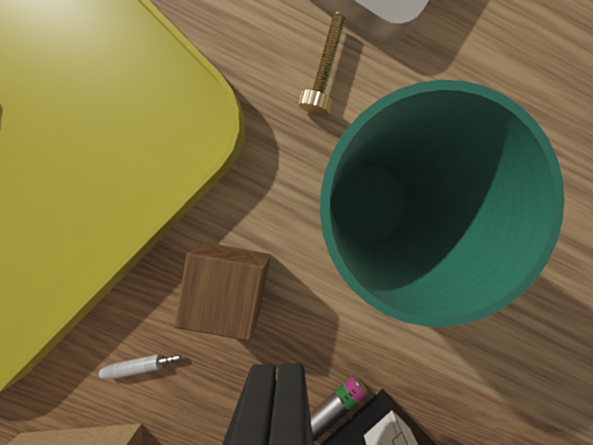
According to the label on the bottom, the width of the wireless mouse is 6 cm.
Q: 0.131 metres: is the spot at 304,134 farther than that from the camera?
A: Yes
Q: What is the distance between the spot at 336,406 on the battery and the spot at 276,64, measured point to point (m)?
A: 0.217 metres
